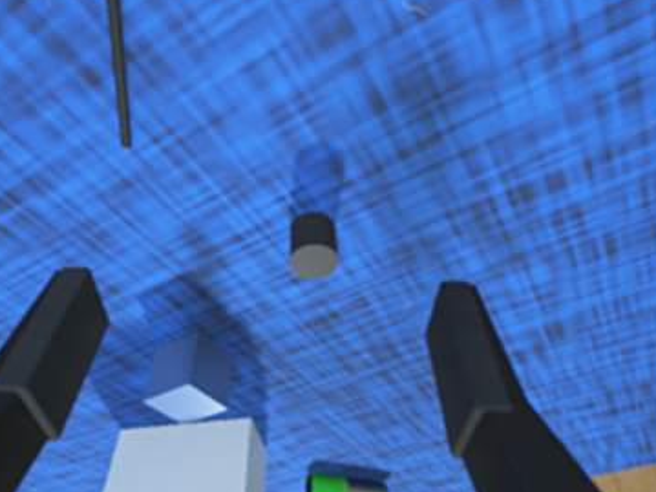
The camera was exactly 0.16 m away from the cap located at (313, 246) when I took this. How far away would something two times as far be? It works out to 0.32 m.
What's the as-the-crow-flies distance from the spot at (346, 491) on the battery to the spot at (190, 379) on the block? 0.195 m
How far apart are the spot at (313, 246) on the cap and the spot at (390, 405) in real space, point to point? Straight line: 0.16 m.
